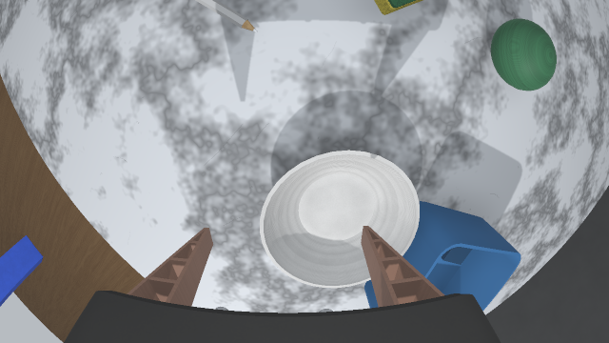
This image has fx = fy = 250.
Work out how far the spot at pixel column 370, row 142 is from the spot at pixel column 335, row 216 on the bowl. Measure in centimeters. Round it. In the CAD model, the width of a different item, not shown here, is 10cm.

7cm.

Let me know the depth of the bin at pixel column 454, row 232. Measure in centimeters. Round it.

18cm.

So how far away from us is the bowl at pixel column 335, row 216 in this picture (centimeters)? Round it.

23cm.

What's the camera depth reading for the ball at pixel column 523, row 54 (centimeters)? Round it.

13cm.

